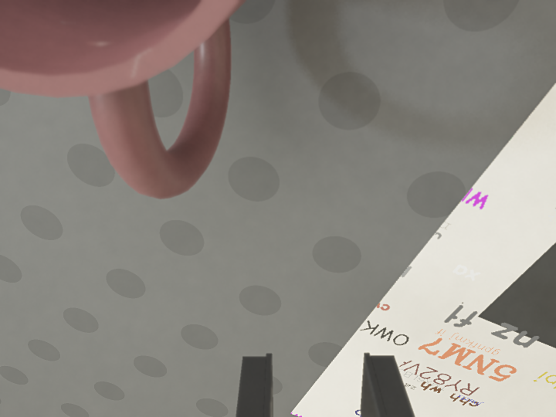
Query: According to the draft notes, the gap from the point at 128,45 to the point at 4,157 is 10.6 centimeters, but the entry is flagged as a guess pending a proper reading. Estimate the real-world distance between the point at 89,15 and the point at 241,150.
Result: 8.8 centimeters
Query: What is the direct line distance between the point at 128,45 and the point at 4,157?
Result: 15 centimeters
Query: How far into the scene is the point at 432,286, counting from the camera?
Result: 18.8 centimeters
